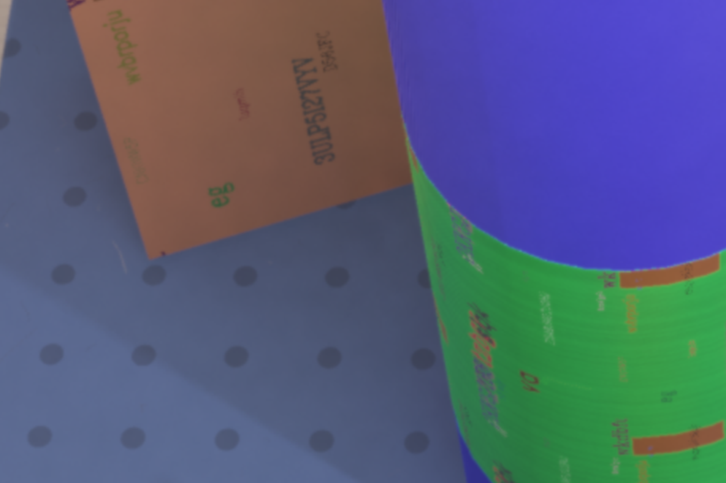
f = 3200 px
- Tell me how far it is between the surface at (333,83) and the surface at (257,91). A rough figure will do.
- 2 cm
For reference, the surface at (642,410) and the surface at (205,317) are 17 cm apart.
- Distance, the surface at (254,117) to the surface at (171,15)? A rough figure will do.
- 5 cm
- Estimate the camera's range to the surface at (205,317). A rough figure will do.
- 78 cm
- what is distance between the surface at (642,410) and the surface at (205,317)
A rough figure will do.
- 17 cm
